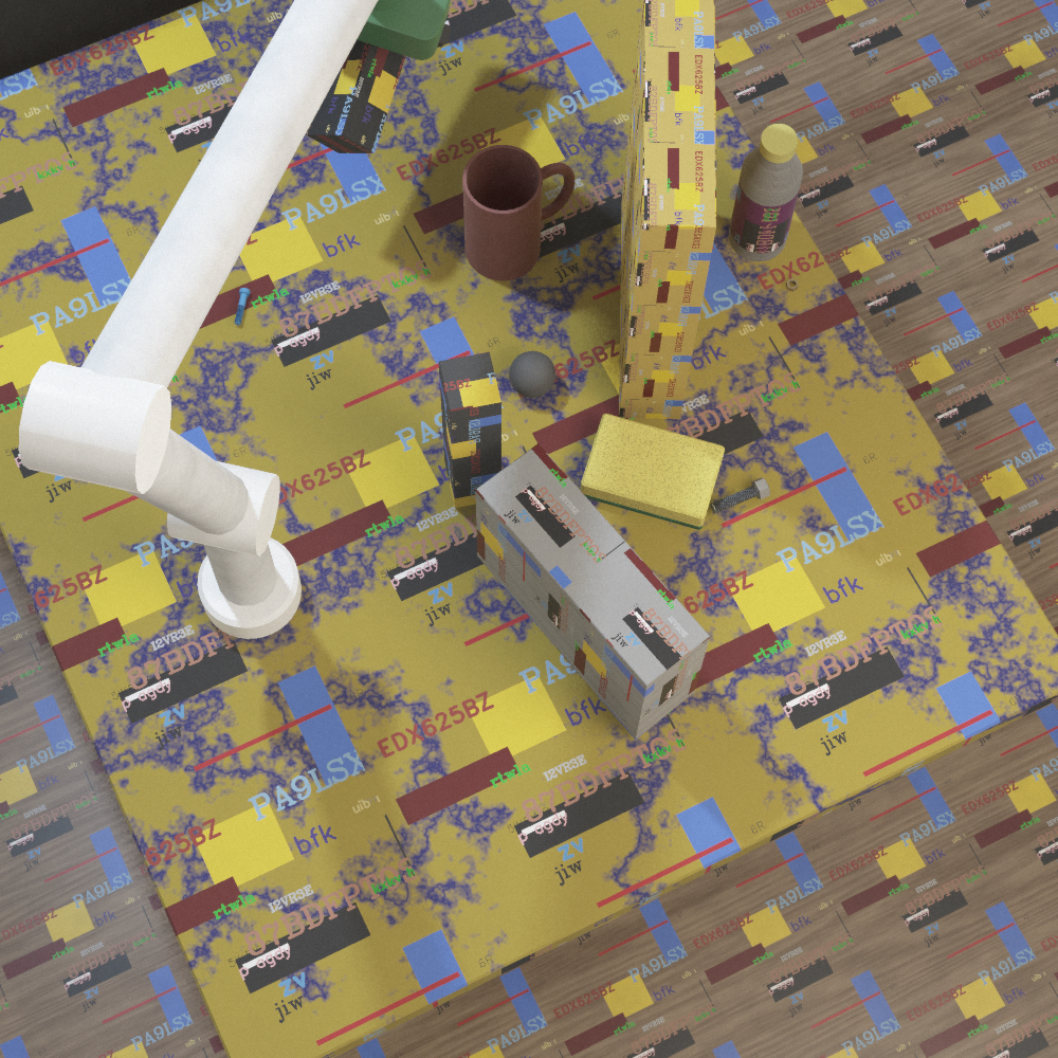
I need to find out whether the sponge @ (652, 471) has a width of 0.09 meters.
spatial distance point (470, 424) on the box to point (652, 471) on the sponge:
0.2 meters
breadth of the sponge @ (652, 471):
0.07 meters
